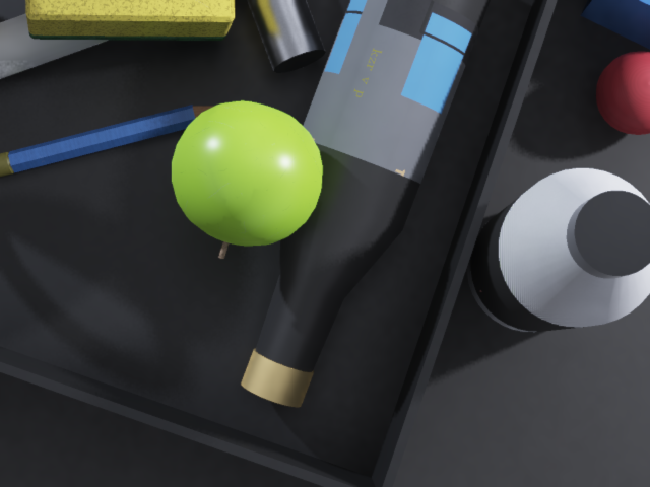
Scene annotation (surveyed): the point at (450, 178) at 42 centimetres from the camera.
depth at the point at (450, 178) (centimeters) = 42
